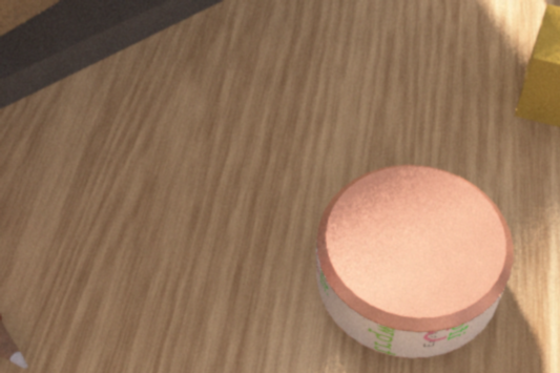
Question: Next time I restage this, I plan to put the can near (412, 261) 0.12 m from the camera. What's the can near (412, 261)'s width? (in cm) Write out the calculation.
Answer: Depth ≈ 31.2 cm
Opposite edges: (316, 261), (513, 261)
Span in the image = 513 - 316 = 197 px
Focal length ≈ 740 px
Real span = depth · span in the image / focal length = 31.2 · 197 / 740 = 8.3 cm
